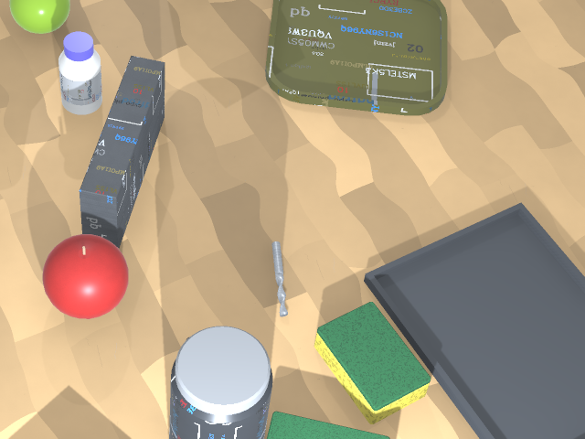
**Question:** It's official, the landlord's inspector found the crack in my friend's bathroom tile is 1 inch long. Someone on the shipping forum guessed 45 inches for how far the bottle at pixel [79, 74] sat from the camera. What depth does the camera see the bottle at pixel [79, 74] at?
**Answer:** approx. 50.8 inches

